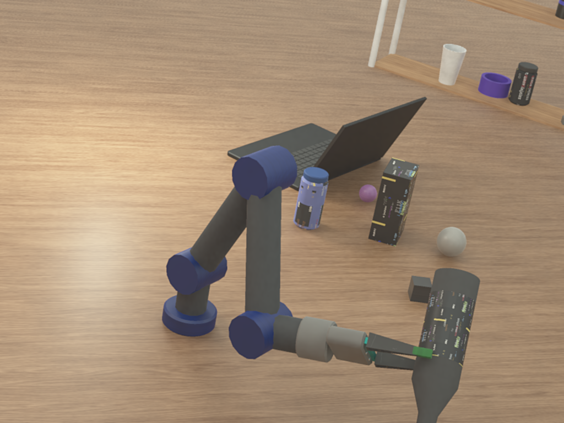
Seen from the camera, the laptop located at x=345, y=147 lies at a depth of 2.79 m.
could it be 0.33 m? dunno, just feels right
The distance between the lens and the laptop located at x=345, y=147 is 2.79 m.
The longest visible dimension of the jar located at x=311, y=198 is 0.14 m.
